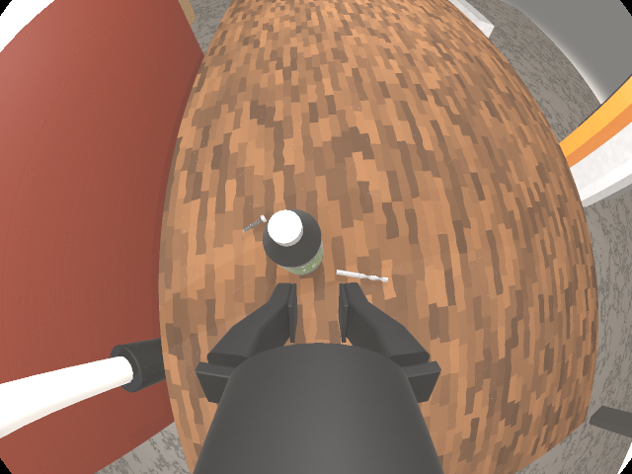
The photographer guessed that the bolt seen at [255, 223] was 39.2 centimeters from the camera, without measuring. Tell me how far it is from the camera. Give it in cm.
33.9 centimeters

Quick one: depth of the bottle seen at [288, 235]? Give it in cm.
20.4 centimeters

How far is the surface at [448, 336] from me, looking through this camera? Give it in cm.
29.3 centimeters

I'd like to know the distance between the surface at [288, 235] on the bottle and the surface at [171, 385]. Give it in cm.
33.7 centimeters

